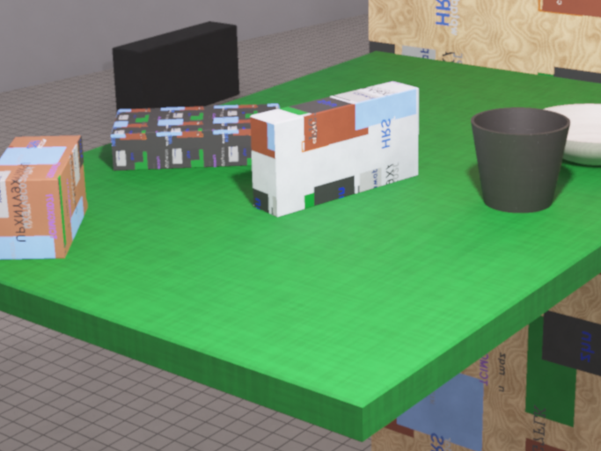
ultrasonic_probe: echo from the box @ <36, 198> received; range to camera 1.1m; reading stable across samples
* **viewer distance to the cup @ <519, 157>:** 1.17m
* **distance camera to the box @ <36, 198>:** 1.1m
